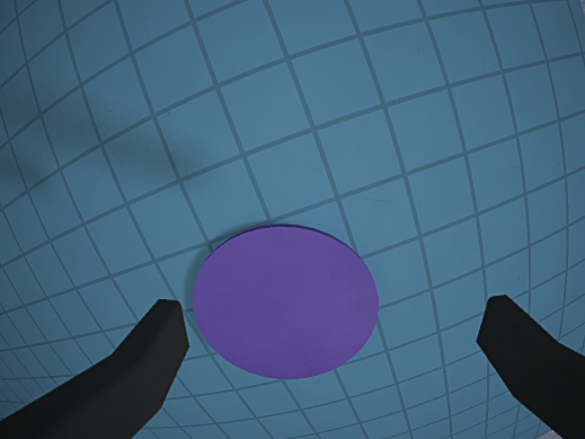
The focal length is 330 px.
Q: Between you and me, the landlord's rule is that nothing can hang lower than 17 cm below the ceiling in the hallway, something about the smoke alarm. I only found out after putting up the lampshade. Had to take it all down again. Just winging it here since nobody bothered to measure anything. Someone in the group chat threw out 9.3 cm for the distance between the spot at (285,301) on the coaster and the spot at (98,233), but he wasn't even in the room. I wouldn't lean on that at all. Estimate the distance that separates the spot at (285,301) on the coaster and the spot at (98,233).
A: 11 cm
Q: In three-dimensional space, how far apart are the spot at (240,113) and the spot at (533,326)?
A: 13.6 cm
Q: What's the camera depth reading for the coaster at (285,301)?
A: 16.7 cm
